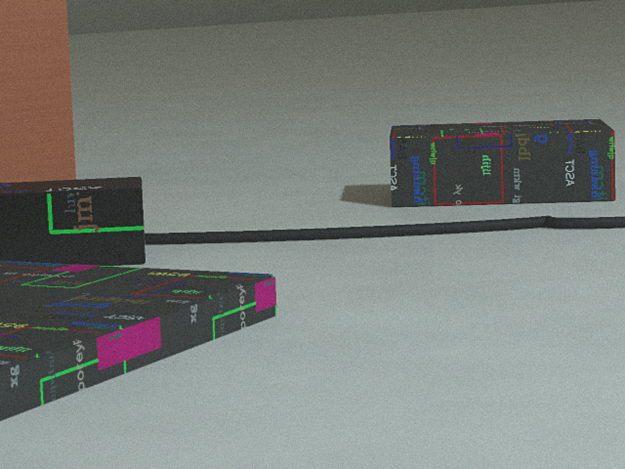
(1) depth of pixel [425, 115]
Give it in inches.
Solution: 63.6 in.
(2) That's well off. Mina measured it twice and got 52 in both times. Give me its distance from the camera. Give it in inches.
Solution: 52 in.
